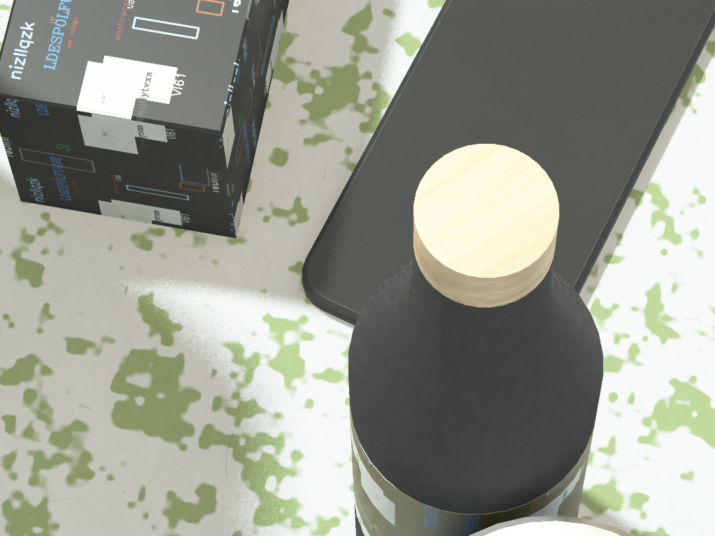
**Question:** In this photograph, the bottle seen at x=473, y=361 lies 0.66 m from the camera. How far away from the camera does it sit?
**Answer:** 0.66 m.

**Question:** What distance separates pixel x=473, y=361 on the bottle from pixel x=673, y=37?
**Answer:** Approximately 0.249 m.

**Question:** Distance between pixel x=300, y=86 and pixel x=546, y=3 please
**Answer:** Approximately 0.077 m.

